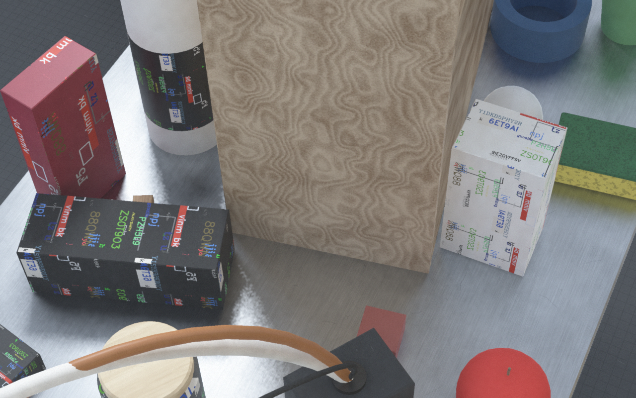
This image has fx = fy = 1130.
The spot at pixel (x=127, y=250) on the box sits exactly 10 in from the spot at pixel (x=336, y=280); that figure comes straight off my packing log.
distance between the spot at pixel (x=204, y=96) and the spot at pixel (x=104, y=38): 53 in.
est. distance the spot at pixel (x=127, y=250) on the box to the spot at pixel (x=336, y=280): 10 in.
